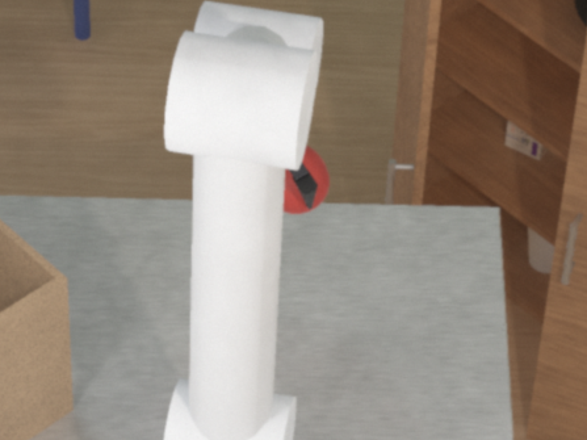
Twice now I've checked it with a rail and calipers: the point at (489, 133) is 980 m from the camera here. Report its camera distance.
980 m can't be right. It looks like about 4.43 m.
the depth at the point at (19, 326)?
Its depth is about 2.9 m.
